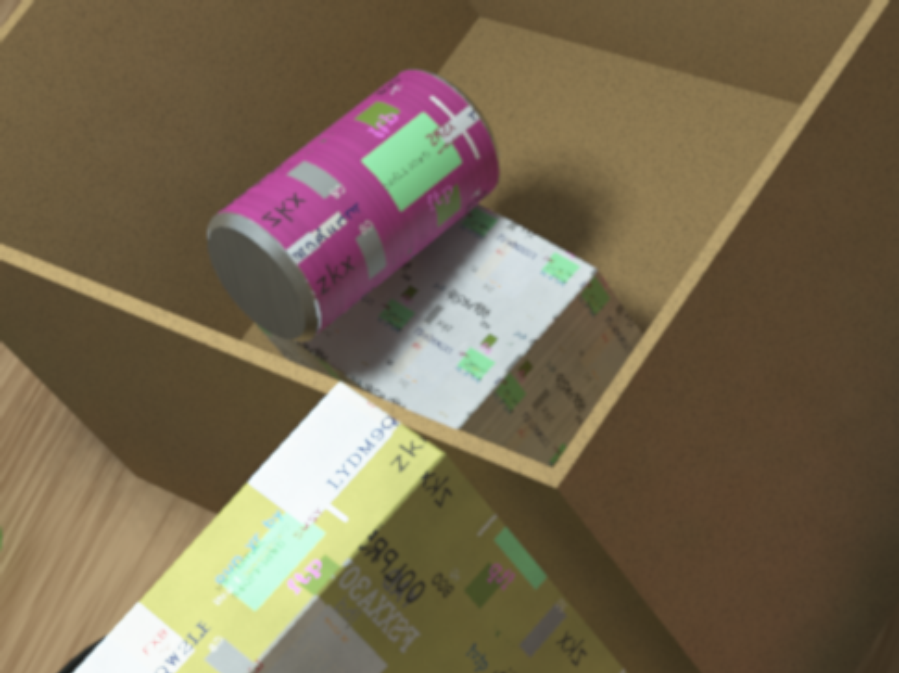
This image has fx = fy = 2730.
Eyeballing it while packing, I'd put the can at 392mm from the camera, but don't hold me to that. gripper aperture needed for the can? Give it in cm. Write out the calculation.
Distance ≈ 116.9 cm
Opposite edges: (308, 143), (402, 264)
Size in pixels = √((402 − 308)² + (264 − 143)²) = 153 px
True size = distance × size in pixels / focal length = 116.9 × 153 / 2730 = 6.6 cm
